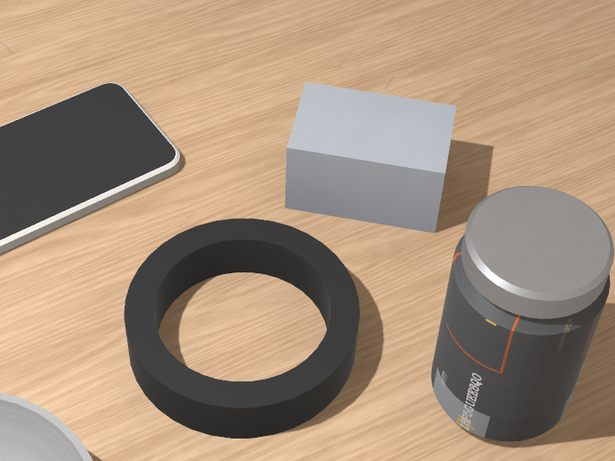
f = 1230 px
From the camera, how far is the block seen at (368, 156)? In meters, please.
0.564 m.

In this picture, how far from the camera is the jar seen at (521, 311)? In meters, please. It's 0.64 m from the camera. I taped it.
0.64 m.

